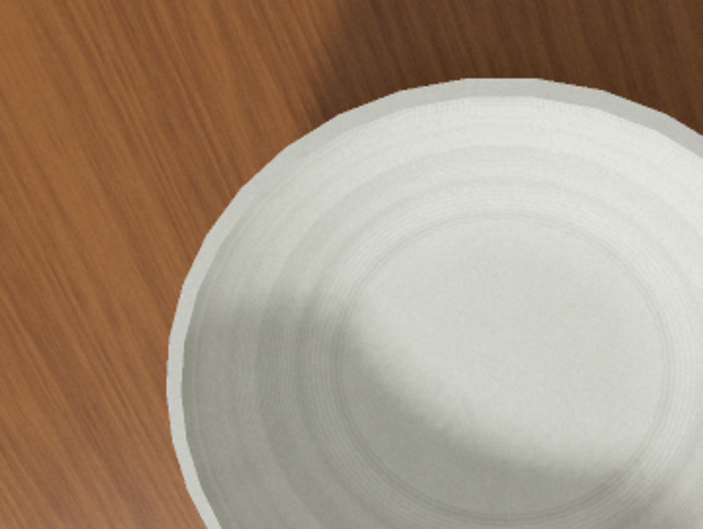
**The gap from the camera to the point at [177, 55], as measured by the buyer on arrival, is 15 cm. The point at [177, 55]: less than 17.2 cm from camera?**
yes

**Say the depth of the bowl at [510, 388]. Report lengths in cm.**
The depth at the bowl at [510, 388] is 15.2 cm.

